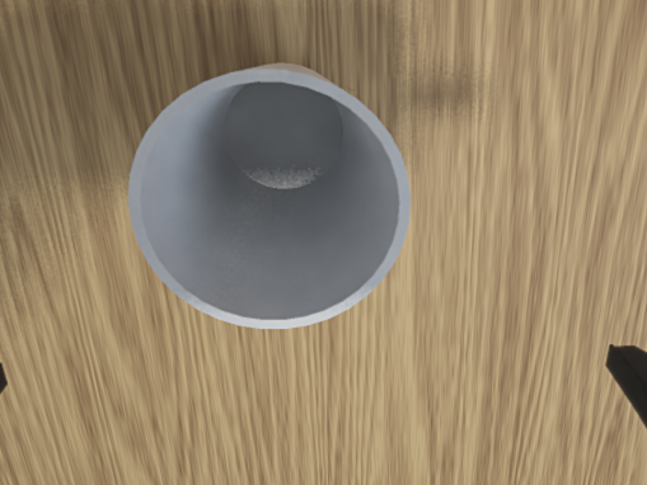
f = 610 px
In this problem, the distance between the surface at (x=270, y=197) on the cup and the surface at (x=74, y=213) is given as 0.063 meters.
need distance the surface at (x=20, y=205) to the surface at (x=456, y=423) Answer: Approx. 0.171 meters
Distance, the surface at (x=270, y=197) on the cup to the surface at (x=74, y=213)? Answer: 0.063 meters
